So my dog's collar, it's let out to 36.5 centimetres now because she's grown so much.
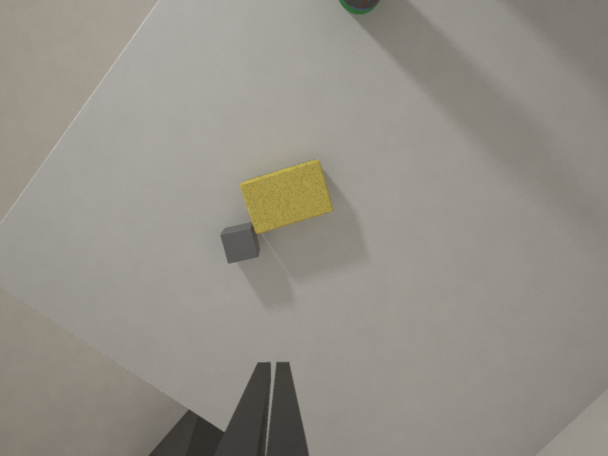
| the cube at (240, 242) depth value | 43.6 centimetres. |
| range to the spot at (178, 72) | 42.6 centimetres. |
